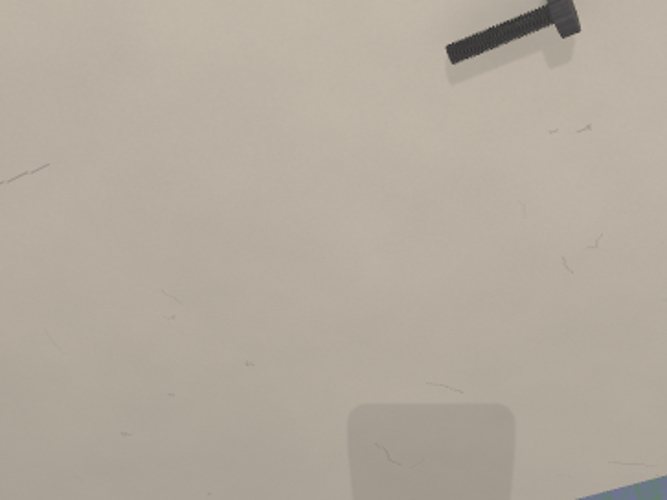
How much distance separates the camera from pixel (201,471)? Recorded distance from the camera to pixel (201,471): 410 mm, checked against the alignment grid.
410 mm
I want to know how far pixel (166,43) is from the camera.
257 mm
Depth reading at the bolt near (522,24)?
235 mm
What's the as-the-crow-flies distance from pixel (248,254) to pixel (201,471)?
136 mm
